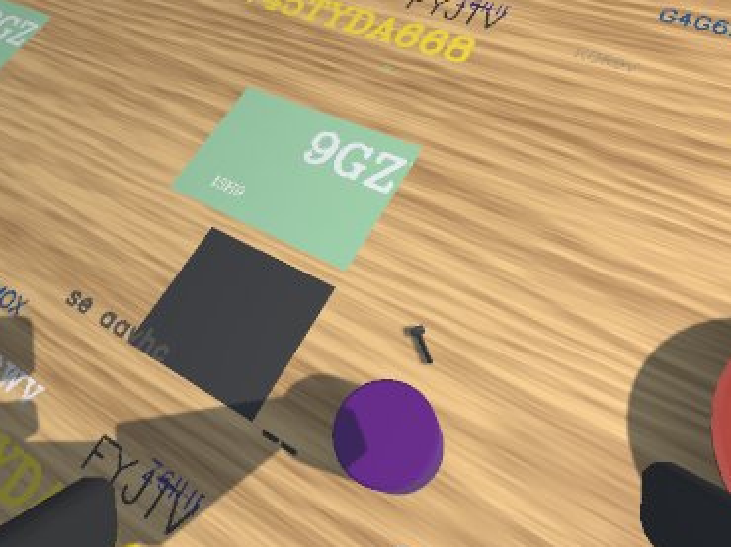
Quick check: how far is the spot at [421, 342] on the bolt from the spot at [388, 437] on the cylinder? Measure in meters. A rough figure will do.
0.06 m

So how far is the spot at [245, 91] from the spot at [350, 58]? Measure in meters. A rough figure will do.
0.08 m

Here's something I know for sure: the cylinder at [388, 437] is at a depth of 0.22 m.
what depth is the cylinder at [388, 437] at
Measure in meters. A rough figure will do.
0.22 m

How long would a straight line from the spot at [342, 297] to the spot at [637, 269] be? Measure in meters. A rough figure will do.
0.16 m

